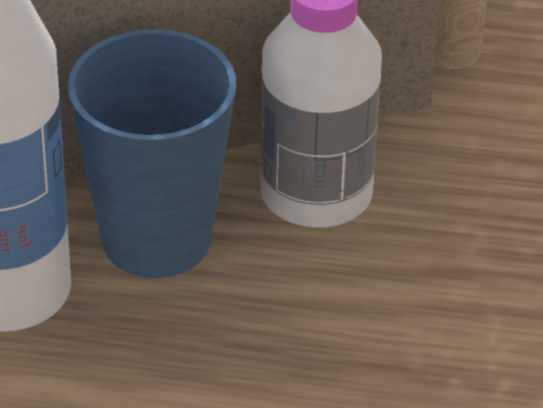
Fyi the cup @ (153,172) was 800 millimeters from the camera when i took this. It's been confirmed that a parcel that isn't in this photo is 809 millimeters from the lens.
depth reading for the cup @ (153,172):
800 millimeters.
